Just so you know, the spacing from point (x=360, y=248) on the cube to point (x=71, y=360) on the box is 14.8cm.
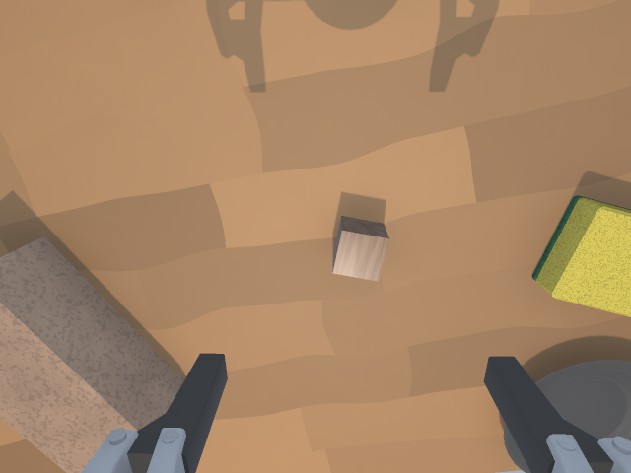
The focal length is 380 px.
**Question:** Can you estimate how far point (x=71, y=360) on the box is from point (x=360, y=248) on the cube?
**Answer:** It comes to 14.8cm.

